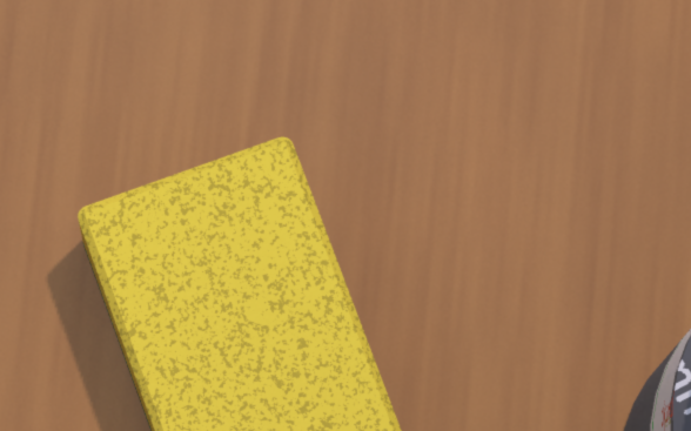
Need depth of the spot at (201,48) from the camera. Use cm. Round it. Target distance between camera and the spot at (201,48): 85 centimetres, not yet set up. 88 centimetres
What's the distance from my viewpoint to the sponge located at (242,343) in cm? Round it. 83 centimetres
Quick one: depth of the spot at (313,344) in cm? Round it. 83 centimetres
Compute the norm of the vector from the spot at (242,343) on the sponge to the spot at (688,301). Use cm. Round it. 12 centimetres
